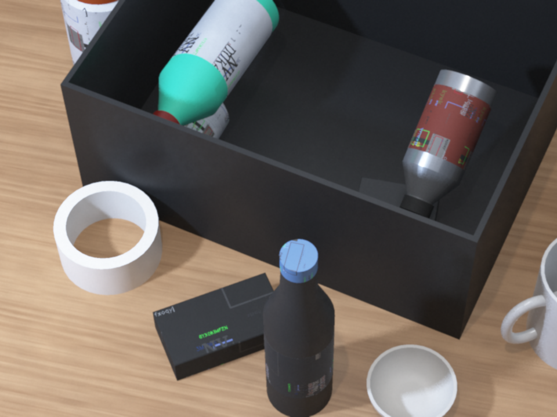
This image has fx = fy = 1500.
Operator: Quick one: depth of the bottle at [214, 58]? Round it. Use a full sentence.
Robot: In camera coordinates, the bottle at [214, 58] has a depth of 1.4 meters.
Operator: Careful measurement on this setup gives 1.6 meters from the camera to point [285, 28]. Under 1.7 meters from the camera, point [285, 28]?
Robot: yes
